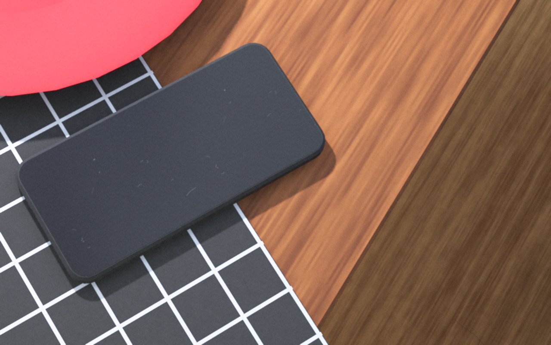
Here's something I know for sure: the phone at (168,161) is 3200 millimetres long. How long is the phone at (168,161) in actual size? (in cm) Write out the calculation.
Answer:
3200 millimetres can't be right, so I'll go by the picture.
Distance ~ 60.7 cm
Edge pixels: (43, 230), (295, 88)
Apparent size = sqrt((295 - 43)**2 + (230 - 88)**2) = 289 px
Focal length ~ 1190 px
True size = distance * apparent size / focal length = 60.7 * 289 / 1190 = 14.7 cm
